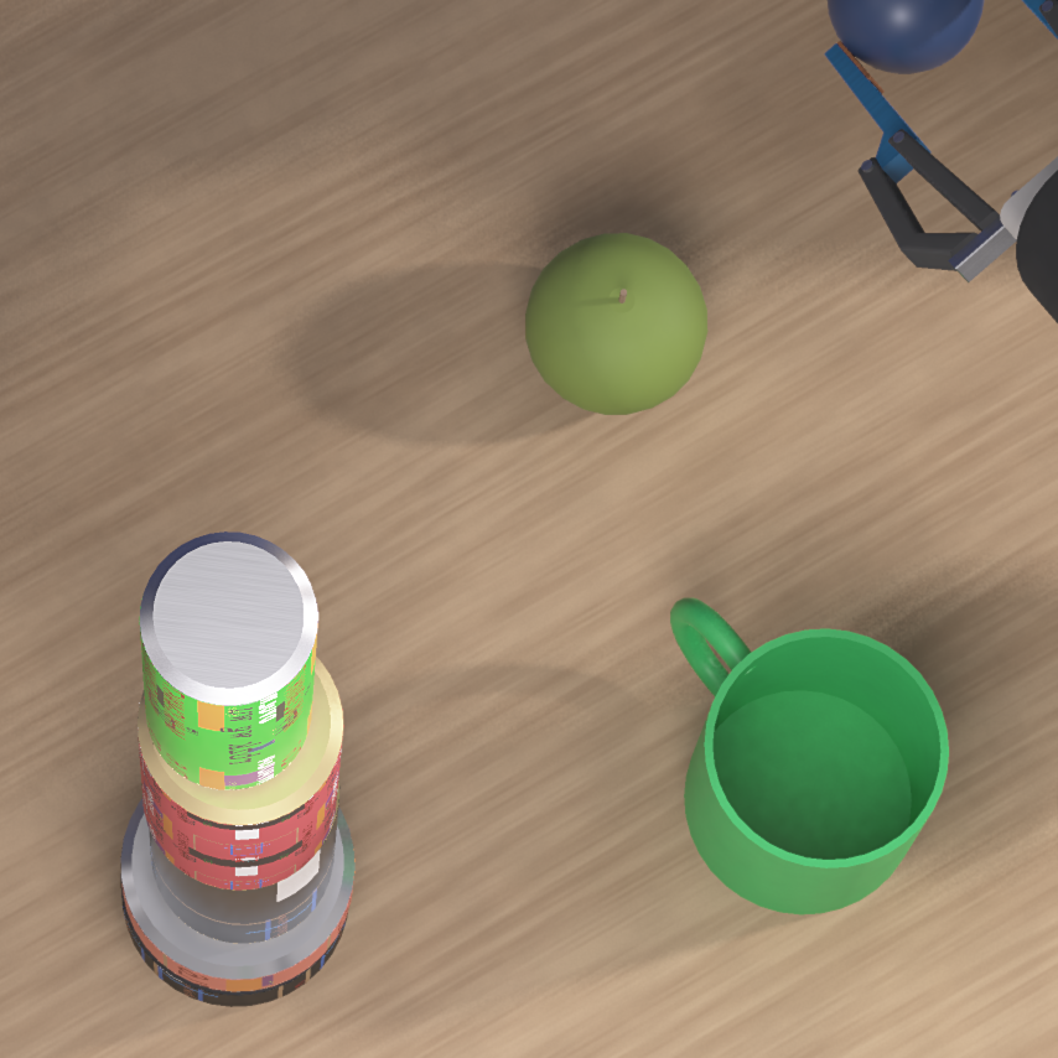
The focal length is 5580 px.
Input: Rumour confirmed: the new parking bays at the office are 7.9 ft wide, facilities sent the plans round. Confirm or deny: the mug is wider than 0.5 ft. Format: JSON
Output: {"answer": false}
